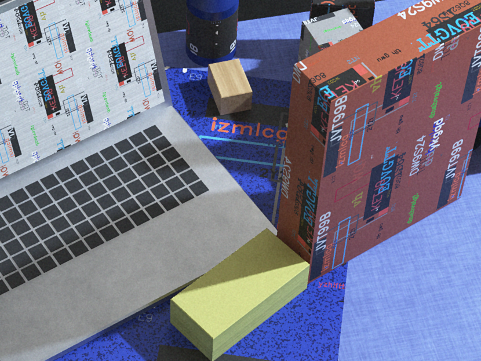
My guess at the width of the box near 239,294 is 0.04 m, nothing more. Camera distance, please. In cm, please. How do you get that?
Real size: about 7.4 cm
Edges: (217, 264), (262, 322)
Size in pixels = sqrt((262 - 217)^2 + (322 - 264)^2) = 73 px
Focal length: about 1460 px
Distance = focal length * real size / size in pixels = 1460 * 7.4 / 73 = 148.0 cm
